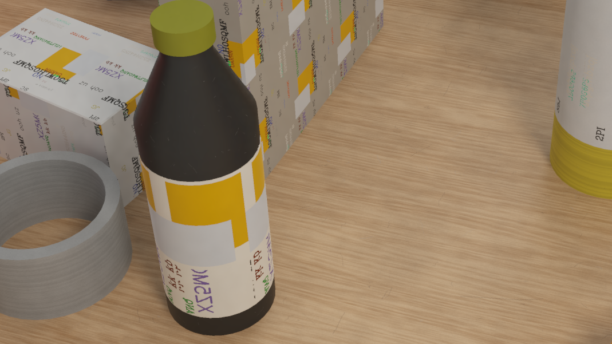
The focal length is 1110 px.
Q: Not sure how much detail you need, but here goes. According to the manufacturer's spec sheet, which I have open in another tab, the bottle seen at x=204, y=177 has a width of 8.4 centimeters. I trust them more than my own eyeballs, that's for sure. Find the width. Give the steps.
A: Actual size ≈ 8.4 cm (as stated)
Answer: 8.4 cm
